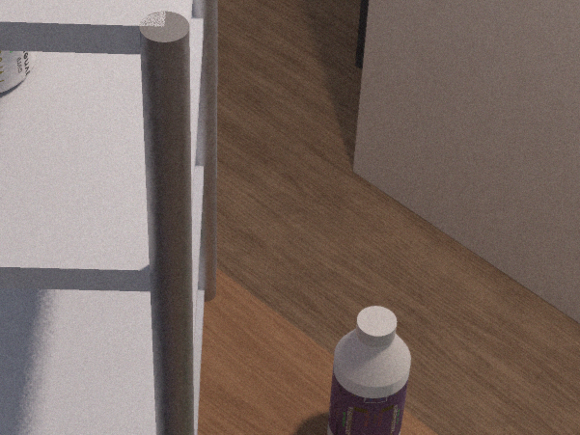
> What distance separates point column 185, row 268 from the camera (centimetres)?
71.3 centimetres
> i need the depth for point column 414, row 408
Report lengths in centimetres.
233 centimetres
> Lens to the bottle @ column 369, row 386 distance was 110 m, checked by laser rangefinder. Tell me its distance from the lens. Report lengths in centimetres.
About 113.9 centimetres, going by the photo. Is 110 m a typo?
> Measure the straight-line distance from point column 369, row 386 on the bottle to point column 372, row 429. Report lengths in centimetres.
5.4 centimetres
